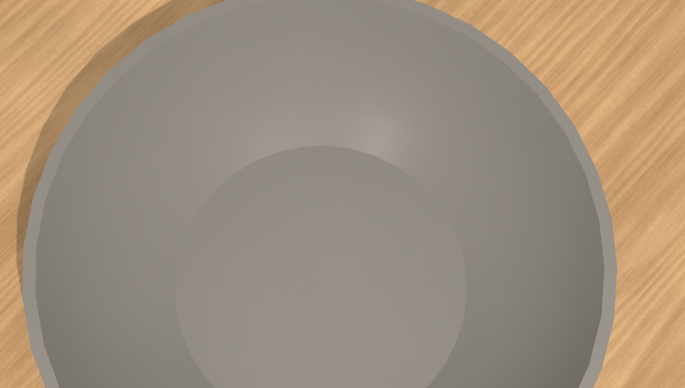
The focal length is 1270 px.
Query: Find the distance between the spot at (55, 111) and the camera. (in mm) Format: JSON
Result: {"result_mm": 343}
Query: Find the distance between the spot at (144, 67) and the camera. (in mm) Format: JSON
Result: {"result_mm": 312}
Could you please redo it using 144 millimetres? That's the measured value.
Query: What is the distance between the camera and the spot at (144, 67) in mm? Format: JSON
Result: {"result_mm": 144}
